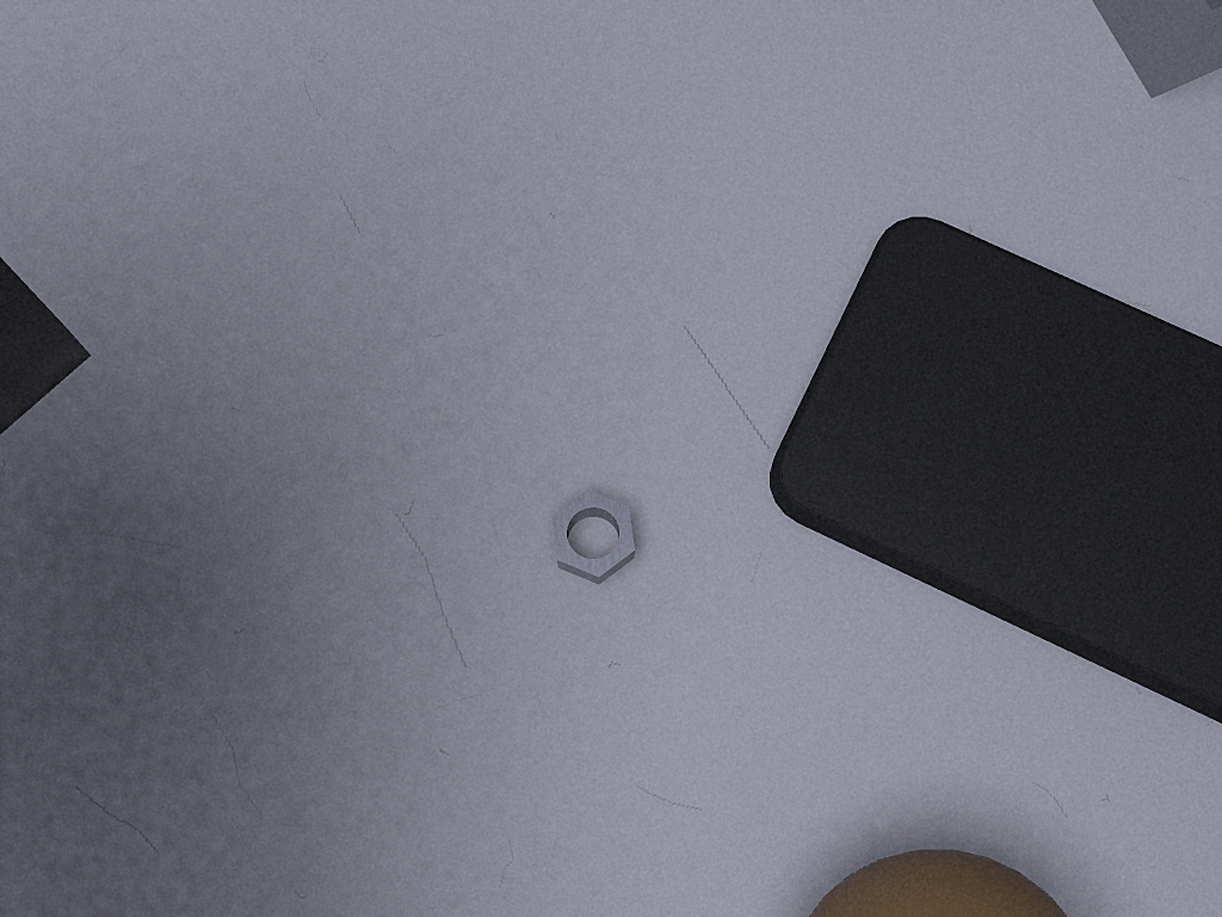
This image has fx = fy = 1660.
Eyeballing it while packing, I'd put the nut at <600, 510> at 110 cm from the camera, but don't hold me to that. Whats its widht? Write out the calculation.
Depth ≈ 34.1 cm
Edges: (554, 542), (631, 532)
Apparent size = sqrt((631 - 554)^2 + (542 - 532)^2) = 78 px
True size = depth * apparent size / focal length = 34.1 * 78 / 1660 = 1.6 cm
